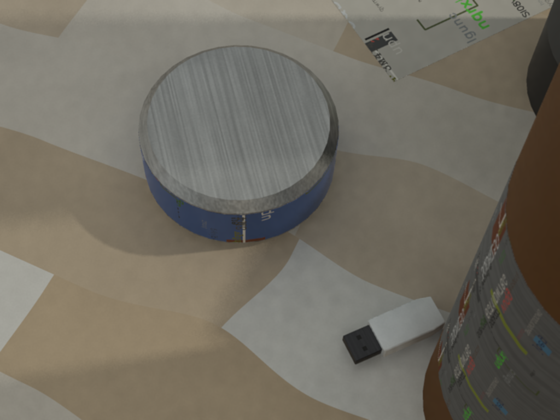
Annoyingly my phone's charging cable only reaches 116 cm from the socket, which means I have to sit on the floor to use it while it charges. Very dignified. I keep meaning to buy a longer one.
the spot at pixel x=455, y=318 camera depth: 34 cm.
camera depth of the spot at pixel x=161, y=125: 43 cm.
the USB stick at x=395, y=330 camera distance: 41 cm.
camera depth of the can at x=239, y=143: 42 cm.
